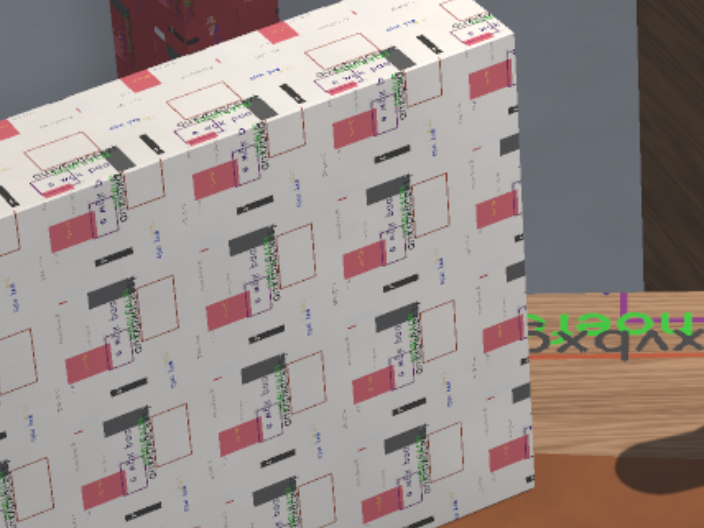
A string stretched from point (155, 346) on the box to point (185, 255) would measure 0.04 m.
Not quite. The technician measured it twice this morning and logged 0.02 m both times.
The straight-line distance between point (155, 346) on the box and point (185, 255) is 0.02 m.
